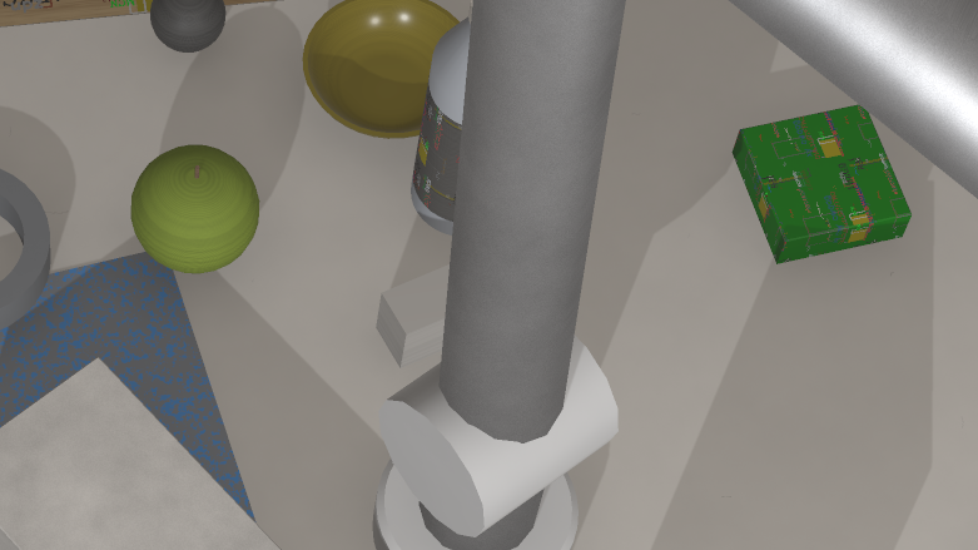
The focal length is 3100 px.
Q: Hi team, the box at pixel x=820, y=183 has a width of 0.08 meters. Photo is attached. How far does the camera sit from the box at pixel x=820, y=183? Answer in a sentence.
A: Measured from the camera, the box at pixel x=820, y=183 is 1.72 meters away.
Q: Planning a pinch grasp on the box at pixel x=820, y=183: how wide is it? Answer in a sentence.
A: The span of the box at pixel x=820, y=183 from edge to edge is 0.08 meters.
